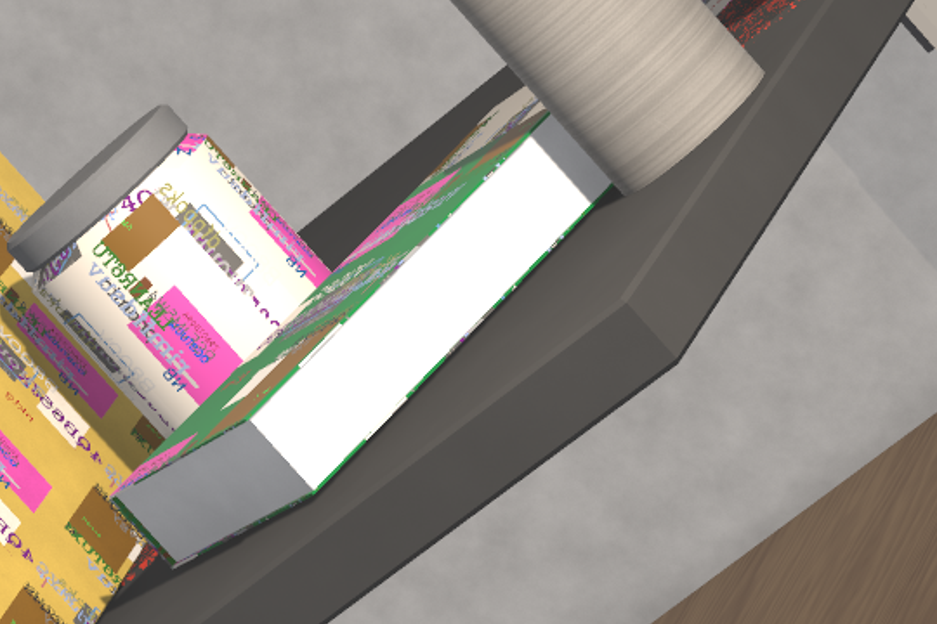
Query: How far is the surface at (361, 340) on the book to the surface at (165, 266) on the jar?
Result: roughly 0.5 feet
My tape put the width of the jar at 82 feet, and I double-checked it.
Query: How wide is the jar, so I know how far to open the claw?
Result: About 0.3 feet, going by the photo. Is 82 feet a typo?
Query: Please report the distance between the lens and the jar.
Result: roughly 6.6 feet
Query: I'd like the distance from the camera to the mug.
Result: roughly 6.1 feet
